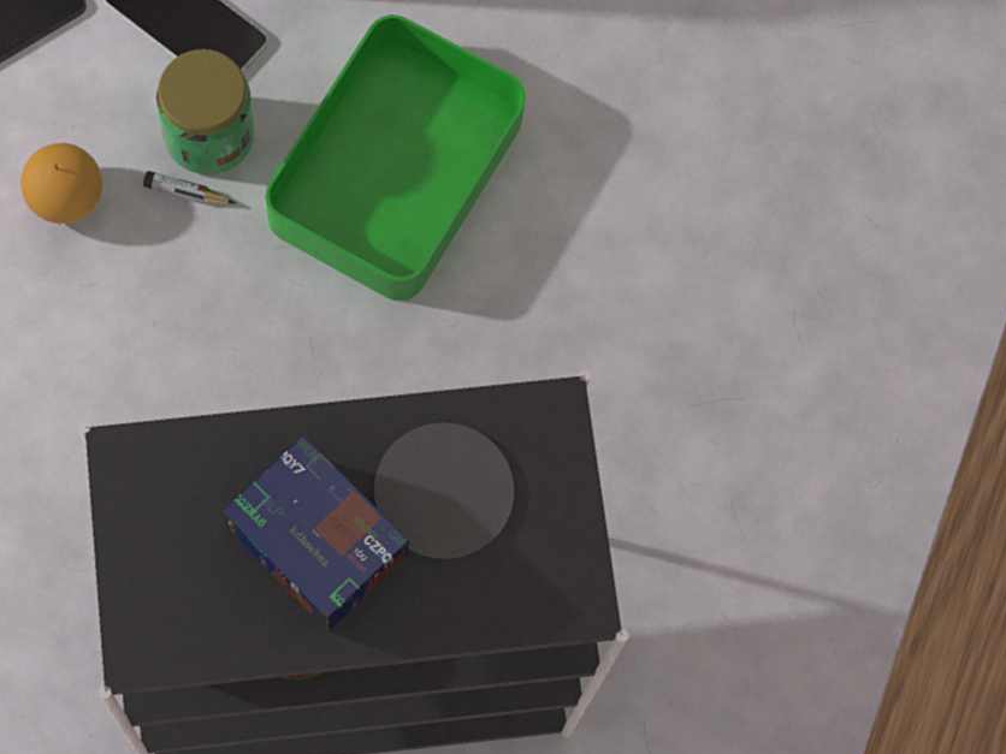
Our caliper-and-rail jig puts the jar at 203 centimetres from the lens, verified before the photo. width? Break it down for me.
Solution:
Depth ~ 203.0 cm (as stated)
Opposite edges: (160, 121), (250, 103)
Apparent span = sqrt((250 - 160)**2 + (121 - 103)**2) = 92 px
Focal length ~ 2320 px
Actual span = depth * apparent span / focal length = 203.0 * 92 / 2320 = 8.1 cm
